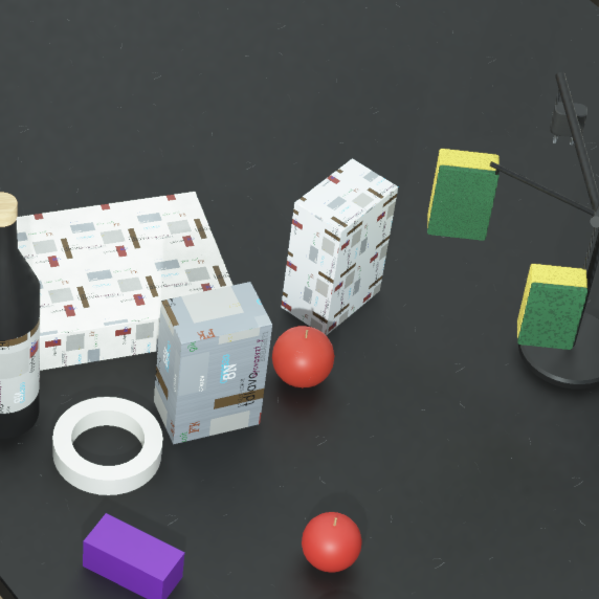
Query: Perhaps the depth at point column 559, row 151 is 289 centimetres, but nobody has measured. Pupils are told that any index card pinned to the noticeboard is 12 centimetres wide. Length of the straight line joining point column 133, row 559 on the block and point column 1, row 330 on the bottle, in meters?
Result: 0.26 metres
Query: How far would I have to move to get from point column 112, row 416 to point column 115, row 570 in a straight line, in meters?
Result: 0.2 metres
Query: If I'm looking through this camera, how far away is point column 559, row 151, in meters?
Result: 2.6 metres
